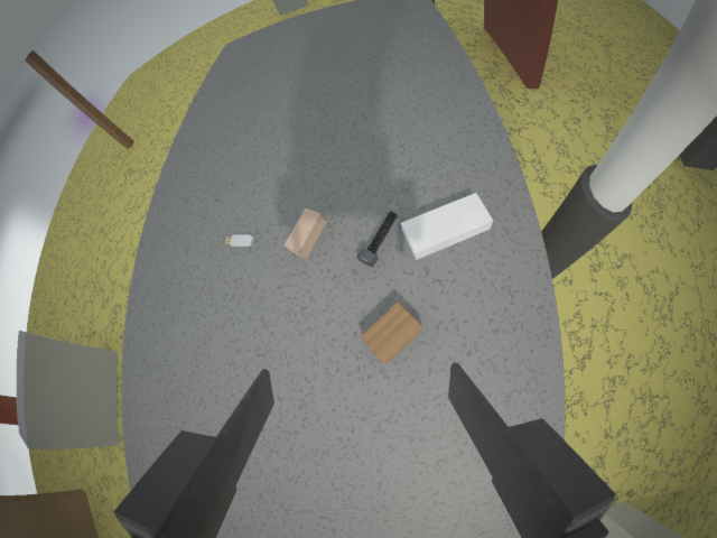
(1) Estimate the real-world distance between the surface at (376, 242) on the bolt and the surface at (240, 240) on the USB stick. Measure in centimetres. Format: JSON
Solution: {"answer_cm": 20.3}
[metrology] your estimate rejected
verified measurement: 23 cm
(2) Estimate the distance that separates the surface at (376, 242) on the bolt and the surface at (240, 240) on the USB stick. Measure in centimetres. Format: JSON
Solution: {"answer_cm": 23}
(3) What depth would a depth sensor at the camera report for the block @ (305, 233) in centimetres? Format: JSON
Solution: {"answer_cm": 39.3}
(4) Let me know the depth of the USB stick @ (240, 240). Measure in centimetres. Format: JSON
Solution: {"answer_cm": 44.5}
